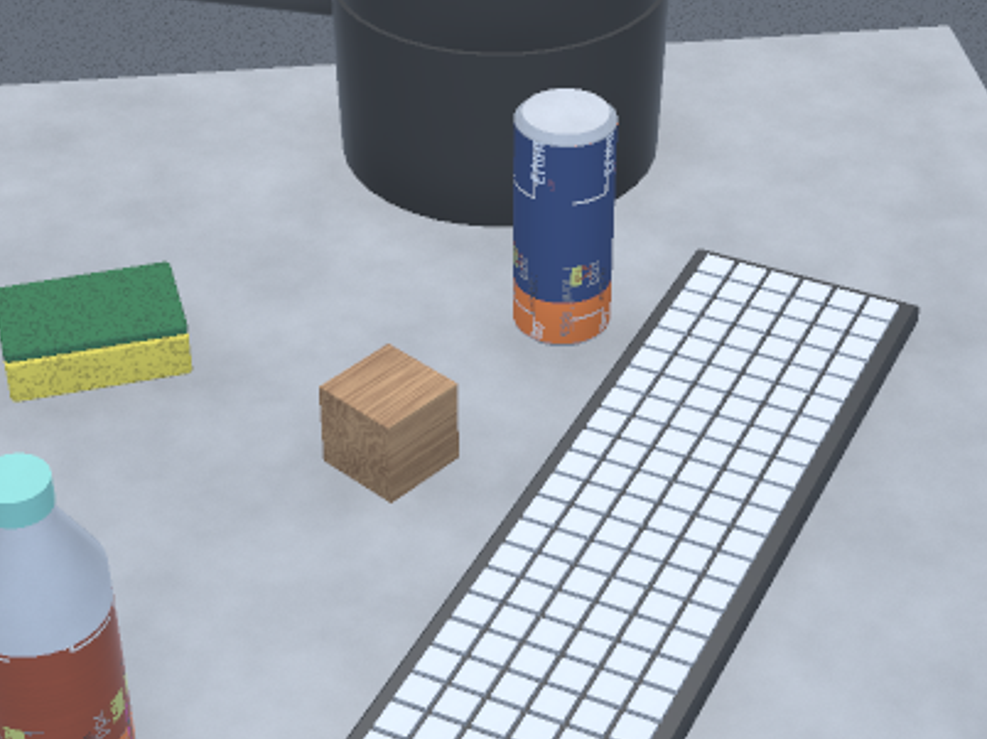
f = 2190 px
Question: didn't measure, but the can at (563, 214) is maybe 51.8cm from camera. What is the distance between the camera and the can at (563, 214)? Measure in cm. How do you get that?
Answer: Real size: about 13.8 cm
Endpoints: (565, 89), (565, 344)
Size in the image = 344 - 89 = 255 px
Depth = focal length * real size / size in the image = 2190 * 13.8 / 255 = 118.5 cm
